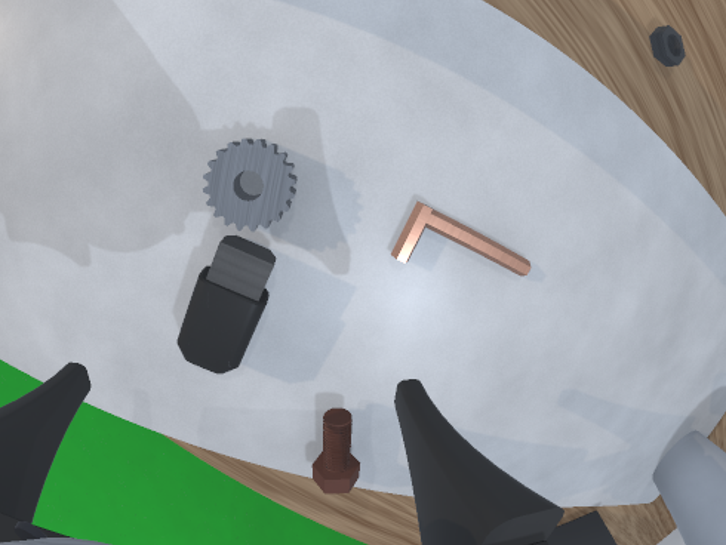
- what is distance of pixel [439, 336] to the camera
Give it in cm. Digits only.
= 15
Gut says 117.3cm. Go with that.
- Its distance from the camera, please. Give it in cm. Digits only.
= 15
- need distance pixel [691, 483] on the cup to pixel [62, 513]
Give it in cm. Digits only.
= 63.4
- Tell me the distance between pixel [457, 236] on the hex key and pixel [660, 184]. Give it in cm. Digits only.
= 11.1
